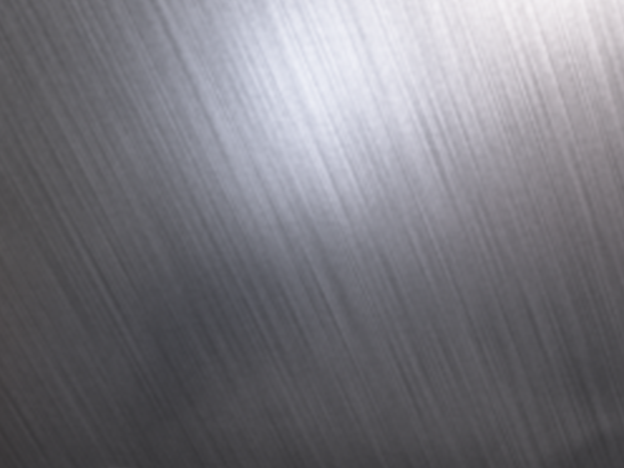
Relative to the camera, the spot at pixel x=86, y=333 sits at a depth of 10.5 cm.
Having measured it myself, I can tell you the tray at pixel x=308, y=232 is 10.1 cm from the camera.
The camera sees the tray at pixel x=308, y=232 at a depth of 10.1 cm.
